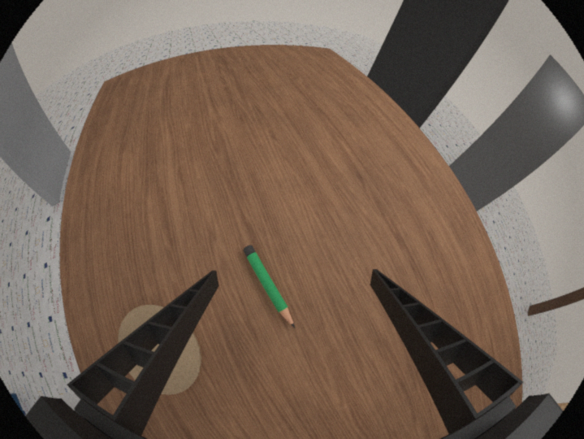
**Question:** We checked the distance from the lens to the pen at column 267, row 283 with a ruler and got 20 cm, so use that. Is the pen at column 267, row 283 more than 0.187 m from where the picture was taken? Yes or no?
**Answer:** Yes.

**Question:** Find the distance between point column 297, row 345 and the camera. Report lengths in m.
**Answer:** About 0.188 m.

